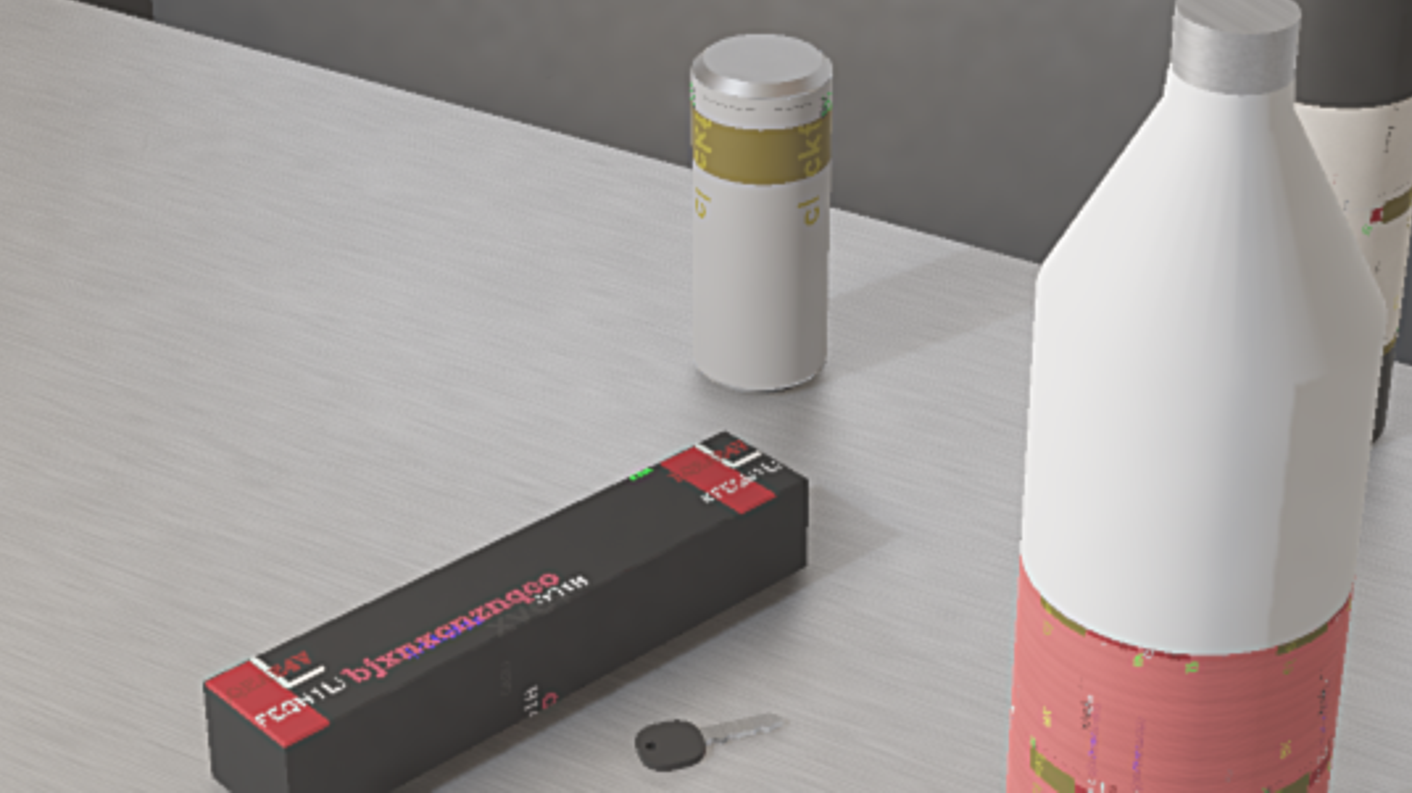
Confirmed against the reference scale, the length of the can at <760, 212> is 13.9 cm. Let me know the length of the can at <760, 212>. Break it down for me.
Real span ≈ 13.9 cm (as stated)
There's nothing to calculate: the length is 13.9 cm.
